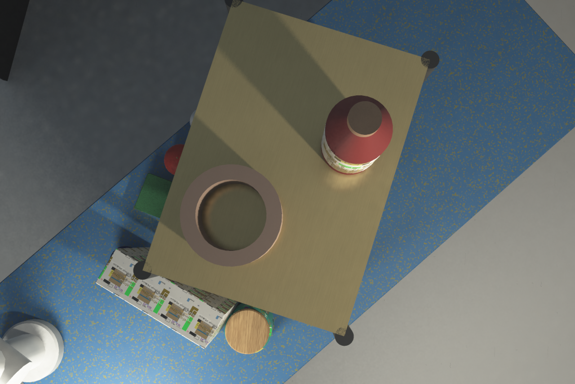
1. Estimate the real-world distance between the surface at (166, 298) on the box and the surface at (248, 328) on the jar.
Roughly 19.1 centimeters.
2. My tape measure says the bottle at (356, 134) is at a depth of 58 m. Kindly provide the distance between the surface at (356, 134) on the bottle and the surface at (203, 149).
Roughly 22.9 centimeters.
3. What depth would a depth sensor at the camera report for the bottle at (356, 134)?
Roughly 58.2 centimeters. The 58 m figure must have the wrong number or unit.
